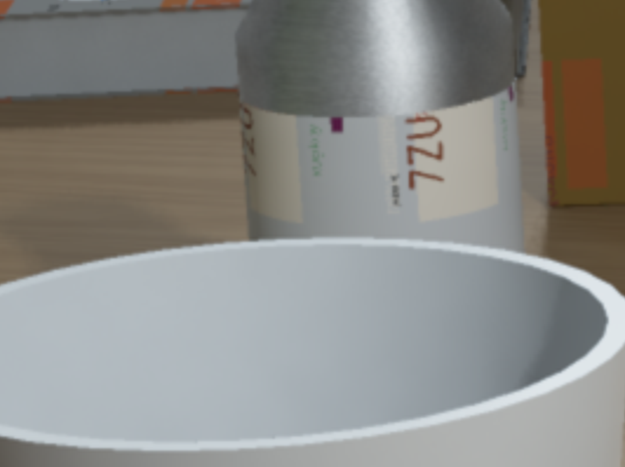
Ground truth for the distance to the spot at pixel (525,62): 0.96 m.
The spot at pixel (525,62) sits 0.96 m from the camera.
